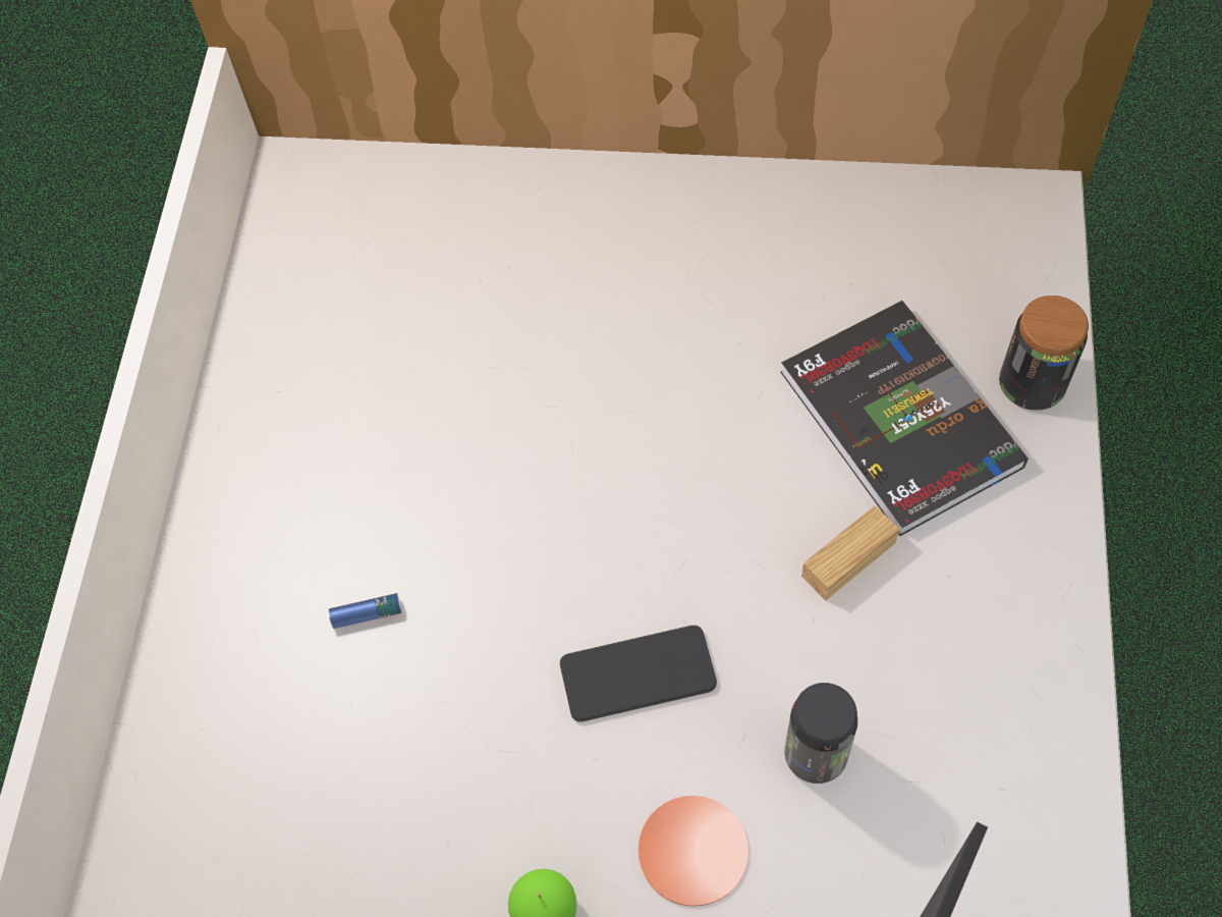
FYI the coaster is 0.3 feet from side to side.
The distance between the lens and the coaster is 4.3 feet.
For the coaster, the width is 0.3 feet.
